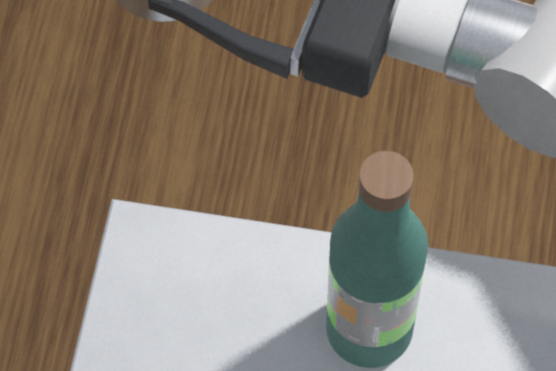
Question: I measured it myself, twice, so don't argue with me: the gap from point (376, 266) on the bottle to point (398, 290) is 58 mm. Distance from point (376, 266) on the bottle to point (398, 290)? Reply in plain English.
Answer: I get 58 mm.

